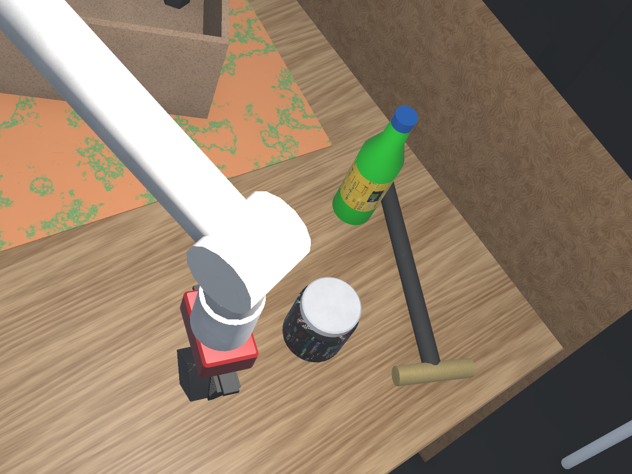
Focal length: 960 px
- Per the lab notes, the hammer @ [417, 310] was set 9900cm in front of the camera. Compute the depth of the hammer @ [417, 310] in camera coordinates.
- That 9900cm doesn't fit this picture. I'd estimate 130cm.
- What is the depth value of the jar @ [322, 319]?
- Close to 117.2cm.
